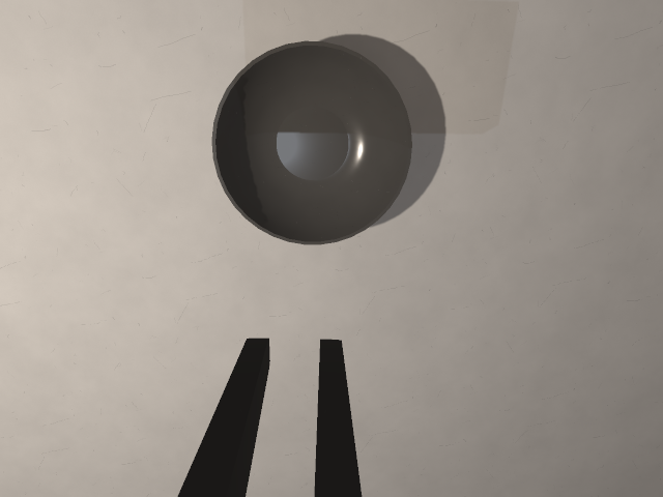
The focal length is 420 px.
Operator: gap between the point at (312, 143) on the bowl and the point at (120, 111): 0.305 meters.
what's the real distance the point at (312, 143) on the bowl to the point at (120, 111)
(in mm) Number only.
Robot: 305
